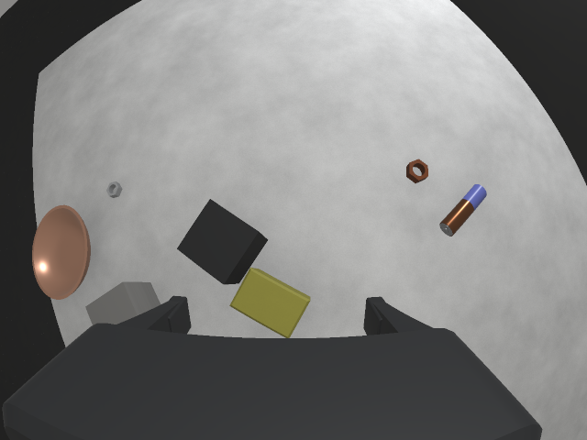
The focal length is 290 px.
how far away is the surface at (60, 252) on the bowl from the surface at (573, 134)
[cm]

71 centimetres

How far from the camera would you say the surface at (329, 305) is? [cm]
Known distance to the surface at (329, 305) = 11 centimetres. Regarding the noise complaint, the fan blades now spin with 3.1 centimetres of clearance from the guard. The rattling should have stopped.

11 centimetres

